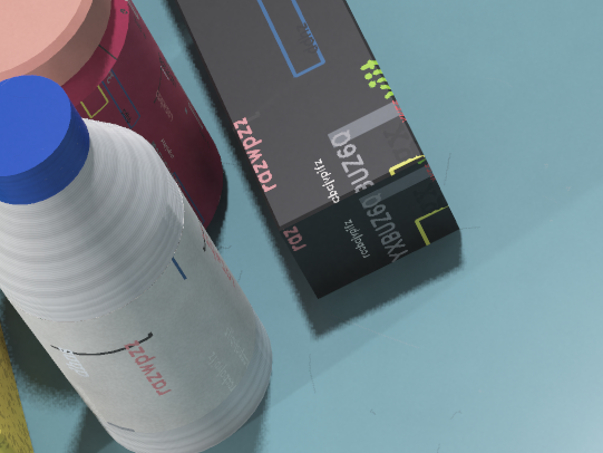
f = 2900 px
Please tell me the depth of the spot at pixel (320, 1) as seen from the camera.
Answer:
Seen from the camera, the spot at pixel (320, 1) lies at a depth of 818 millimetres.
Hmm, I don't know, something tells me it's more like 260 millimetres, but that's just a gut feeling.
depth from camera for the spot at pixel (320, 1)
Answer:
The depth of the spot at pixel (320, 1) is 818 millimetres.
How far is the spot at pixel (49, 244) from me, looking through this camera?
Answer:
The depth of the spot at pixel (49, 244) is 719 millimetres.
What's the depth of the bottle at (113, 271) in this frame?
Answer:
The bottle at (113, 271) has a depth from the camera of 724 millimetres.
